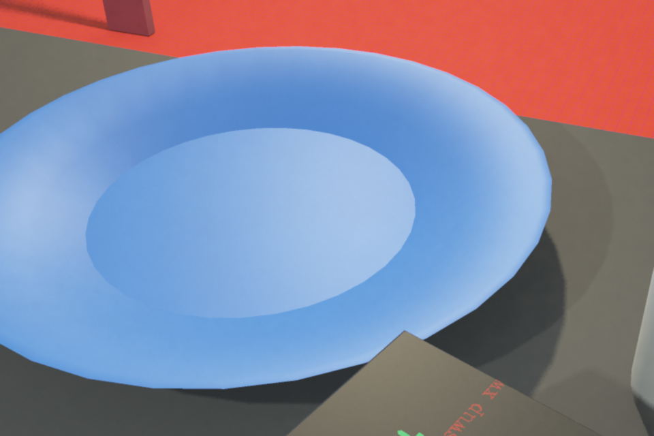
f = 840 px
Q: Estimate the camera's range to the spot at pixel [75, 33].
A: It's about 102.4 inches away.
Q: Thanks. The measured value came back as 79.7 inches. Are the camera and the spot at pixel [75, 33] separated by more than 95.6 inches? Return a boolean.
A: false
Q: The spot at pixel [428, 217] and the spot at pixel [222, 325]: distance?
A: Straight line: 2.3 inches.
